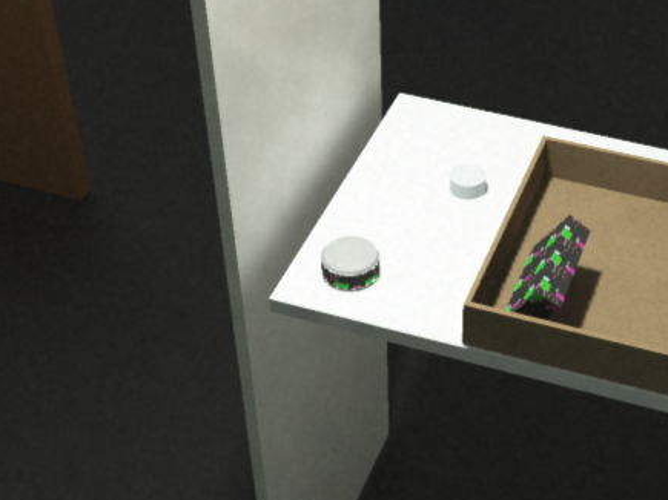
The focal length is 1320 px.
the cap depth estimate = 203 cm
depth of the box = 178 cm
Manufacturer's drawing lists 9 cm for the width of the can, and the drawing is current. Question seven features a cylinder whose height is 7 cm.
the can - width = 9 cm
